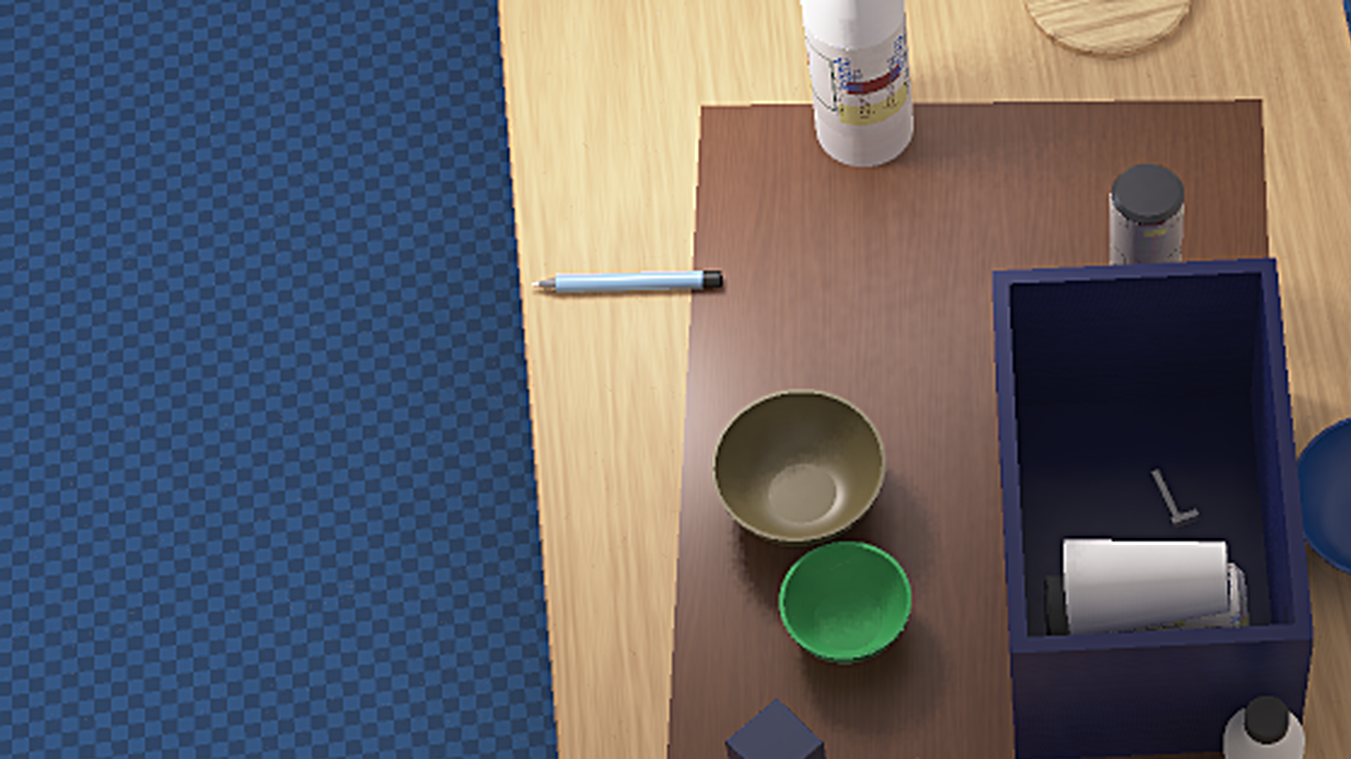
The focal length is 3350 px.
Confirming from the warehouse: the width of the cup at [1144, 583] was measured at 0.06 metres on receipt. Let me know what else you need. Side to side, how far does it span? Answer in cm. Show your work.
Real size ≈ 6.0 cm (as stated)
No estimate is needed, so the answer is 6.0 cm.
